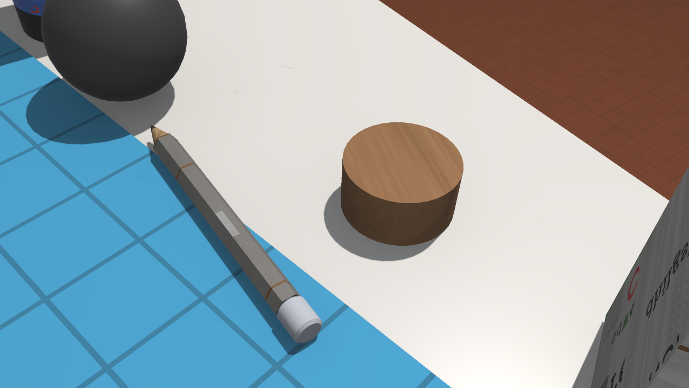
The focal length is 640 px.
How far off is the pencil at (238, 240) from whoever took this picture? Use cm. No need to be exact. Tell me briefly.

21 cm or so.

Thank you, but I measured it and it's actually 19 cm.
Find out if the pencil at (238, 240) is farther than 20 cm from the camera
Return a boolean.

false

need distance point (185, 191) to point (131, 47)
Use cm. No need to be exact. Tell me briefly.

Straight line: 5 cm.

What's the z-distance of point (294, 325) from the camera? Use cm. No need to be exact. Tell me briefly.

It's 17 cm away.

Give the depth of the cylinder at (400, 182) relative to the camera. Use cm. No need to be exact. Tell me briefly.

Depth: 20 cm.

